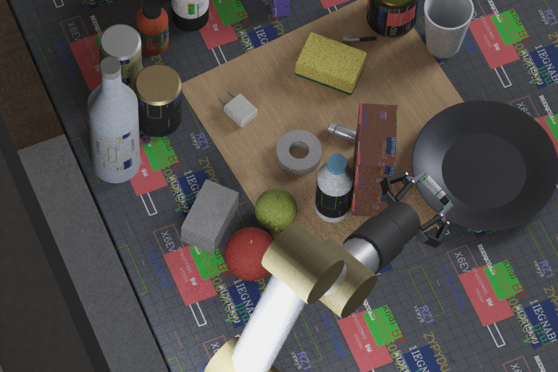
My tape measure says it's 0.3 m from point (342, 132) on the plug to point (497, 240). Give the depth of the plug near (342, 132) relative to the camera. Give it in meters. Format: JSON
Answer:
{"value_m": 4.1}
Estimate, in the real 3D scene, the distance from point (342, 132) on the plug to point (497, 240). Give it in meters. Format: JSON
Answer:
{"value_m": 0.3}
